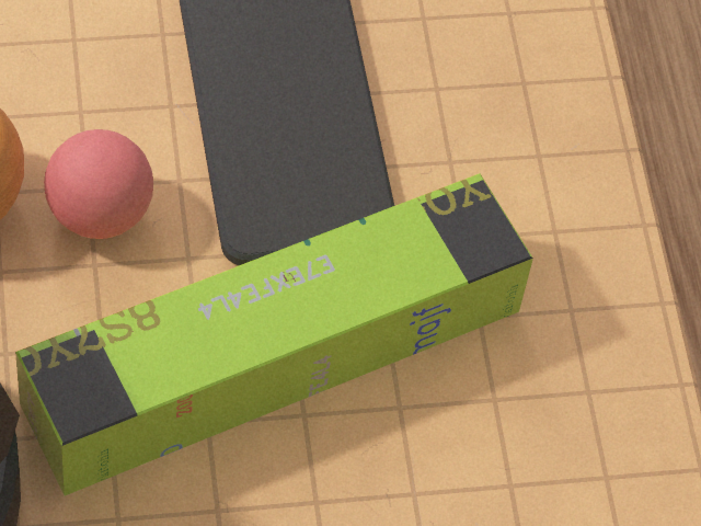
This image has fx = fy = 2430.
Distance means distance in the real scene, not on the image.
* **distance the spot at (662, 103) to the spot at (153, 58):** 106 cm.
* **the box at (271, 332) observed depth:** 90 cm.
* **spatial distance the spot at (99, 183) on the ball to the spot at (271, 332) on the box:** 9 cm.
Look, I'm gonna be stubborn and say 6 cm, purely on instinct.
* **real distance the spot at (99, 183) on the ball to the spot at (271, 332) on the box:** 9 cm.
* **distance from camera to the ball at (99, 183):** 93 cm.
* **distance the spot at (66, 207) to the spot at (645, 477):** 24 cm.
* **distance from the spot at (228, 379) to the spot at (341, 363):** 5 cm.
